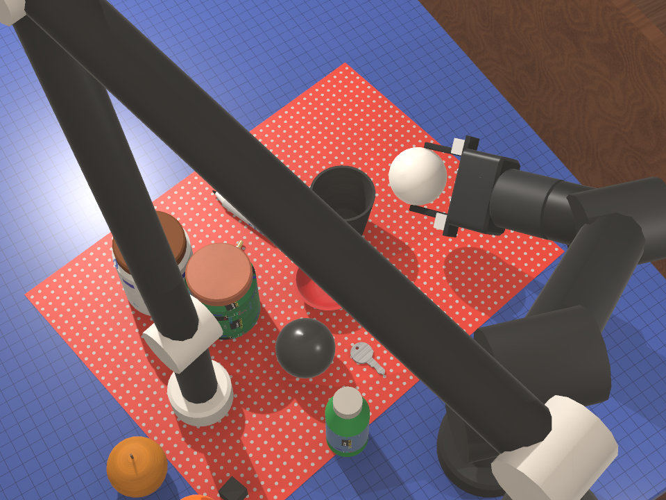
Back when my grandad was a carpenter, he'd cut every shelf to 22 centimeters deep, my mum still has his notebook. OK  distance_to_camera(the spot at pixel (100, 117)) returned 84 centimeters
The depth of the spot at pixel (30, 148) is 147 centimeters.
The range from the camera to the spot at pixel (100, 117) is 84 centimeters.
